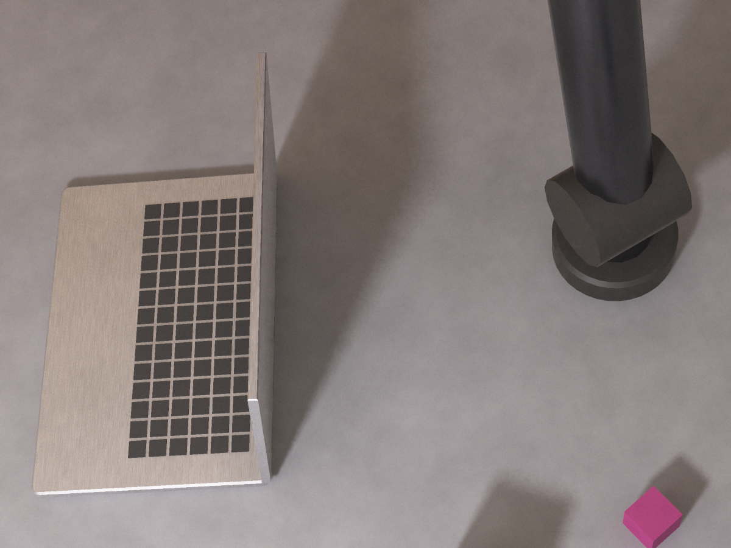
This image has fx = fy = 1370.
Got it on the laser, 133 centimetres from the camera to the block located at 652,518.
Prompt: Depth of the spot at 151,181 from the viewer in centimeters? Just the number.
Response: 161

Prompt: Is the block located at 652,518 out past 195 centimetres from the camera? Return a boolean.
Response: False

